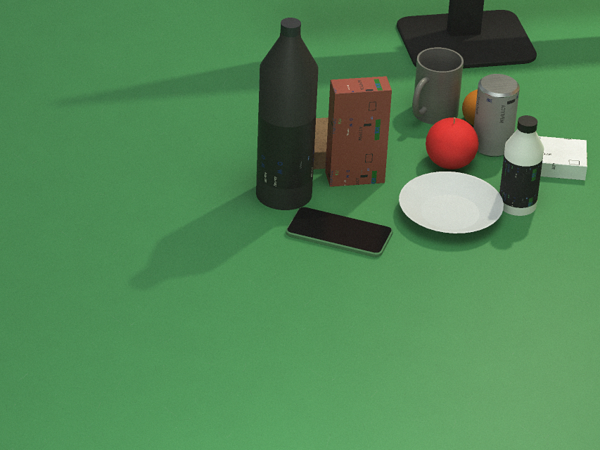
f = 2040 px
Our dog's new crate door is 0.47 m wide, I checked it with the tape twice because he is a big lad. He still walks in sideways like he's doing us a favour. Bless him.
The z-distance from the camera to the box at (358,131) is 3.15 m.
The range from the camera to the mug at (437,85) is 3.31 m.
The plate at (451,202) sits 3.18 m from the camera.
